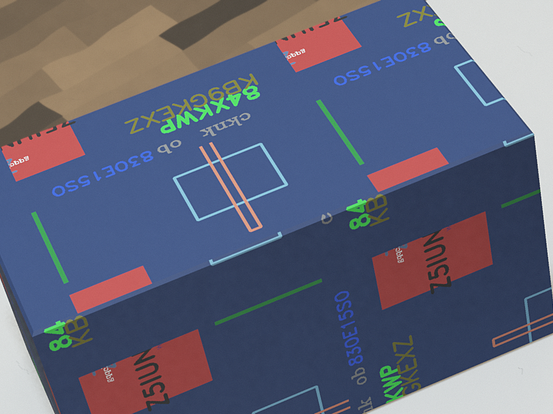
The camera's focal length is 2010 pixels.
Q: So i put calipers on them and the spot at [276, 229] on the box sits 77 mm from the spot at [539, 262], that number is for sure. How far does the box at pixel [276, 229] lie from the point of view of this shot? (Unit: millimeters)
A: 469 mm
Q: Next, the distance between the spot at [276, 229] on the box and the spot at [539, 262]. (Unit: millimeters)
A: 77 mm
